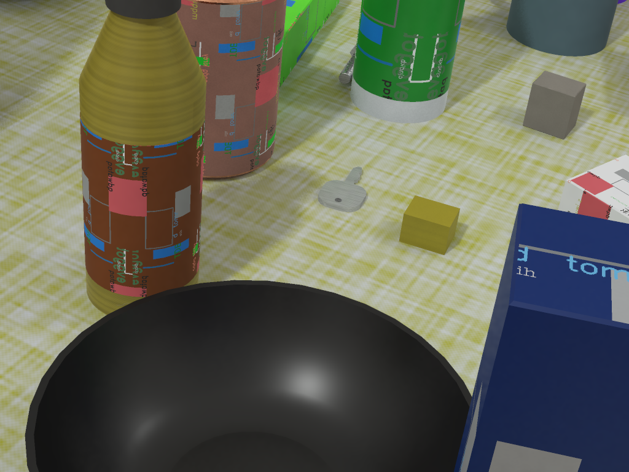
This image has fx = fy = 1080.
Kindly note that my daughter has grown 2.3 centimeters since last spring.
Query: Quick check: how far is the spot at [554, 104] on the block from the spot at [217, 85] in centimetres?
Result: Approximately 22.3 centimeters.
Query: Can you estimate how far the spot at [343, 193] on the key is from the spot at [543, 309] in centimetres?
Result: Approximately 37.4 centimeters.
